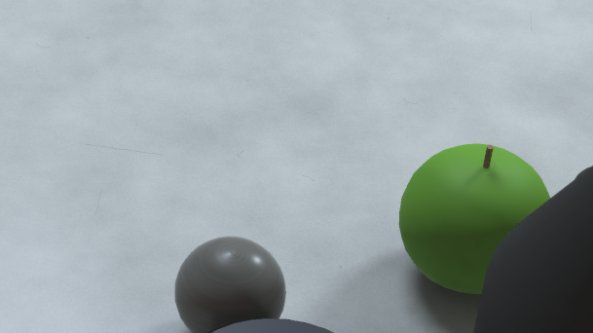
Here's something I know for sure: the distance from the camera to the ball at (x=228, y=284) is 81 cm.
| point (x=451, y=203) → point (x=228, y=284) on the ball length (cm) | 11.9 |
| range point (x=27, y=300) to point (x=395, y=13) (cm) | 32.6 |
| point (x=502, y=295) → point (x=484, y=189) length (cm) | 38.5 |
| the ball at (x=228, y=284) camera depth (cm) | 81 |
